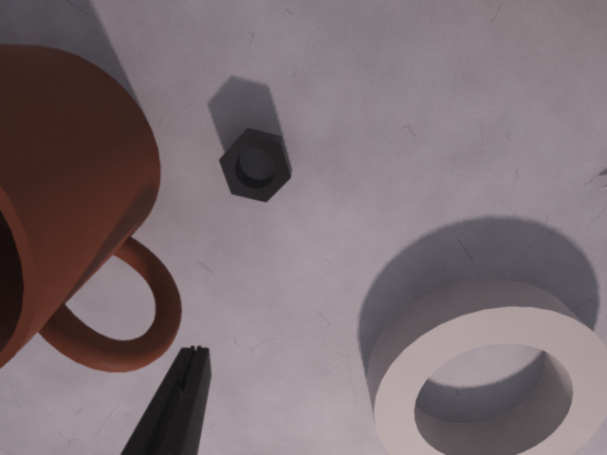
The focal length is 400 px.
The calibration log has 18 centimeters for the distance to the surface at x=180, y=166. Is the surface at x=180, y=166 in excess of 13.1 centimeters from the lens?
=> Yes.
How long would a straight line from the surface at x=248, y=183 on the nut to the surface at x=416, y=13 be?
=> 9.5 centimeters.
